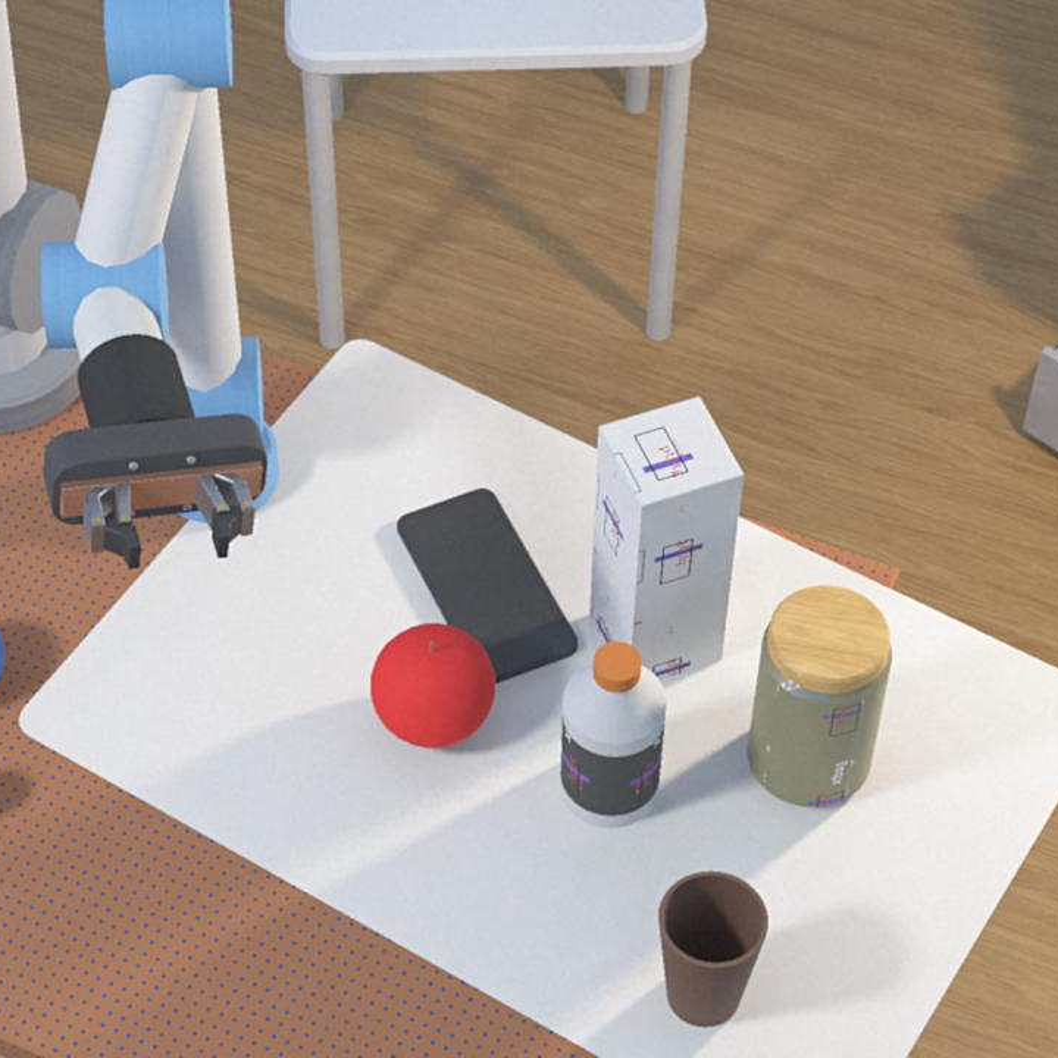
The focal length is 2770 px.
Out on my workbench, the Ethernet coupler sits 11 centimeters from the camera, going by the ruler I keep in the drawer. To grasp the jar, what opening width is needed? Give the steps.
Depth ≈ 173.1 cm
Edge pixels: (755, 687), (882, 704)
Apparent size = sqrt((882 - 755)^2 + (704 - 687)^2) = 128 px
Actual size = depth * apparent size / focal length = 173.1 * 128 / 2770 = 8.0 cm
